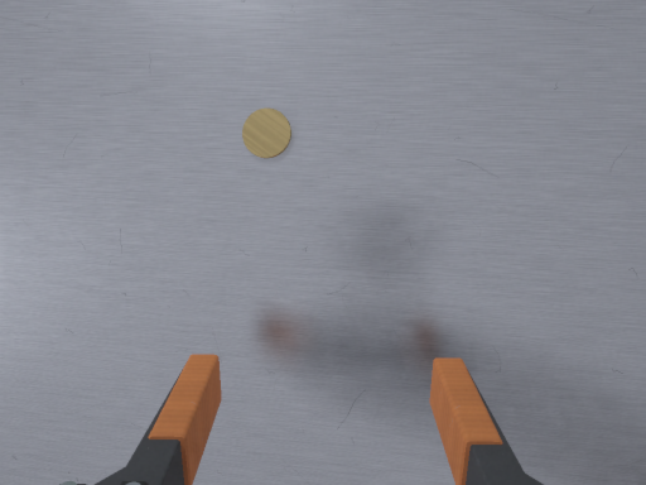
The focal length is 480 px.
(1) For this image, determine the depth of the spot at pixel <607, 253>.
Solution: The spot at pixel <607, 253> sits 20.3 centimetres from the camera.
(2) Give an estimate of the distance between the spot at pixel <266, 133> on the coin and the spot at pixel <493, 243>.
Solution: Straight-line distance, the spot at pixel <266, 133> on the coin to the spot at pixel <493, 243>: 11.1 centimetres.
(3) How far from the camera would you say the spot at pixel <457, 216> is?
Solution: The spot at pixel <457, 216> sits 21.1 centimetres from the camera.
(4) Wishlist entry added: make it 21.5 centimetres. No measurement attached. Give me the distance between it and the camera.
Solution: The range from the camera to the spot at pixel <457, 216> is 21.1 centimetres.
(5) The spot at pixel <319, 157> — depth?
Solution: The distance between the lens and the spot at pixel <319, 157> is 21.8 centimetres.
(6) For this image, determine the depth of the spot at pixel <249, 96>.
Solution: The range from the camera to the spot at pixel <249, 96> is 22.2 centimetres.
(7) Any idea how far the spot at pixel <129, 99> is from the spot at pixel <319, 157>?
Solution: Measured in 3D, the distance from the spot at pixel <129, 99> to the spot at pixel <319, 157> is 9.5 centimetres.
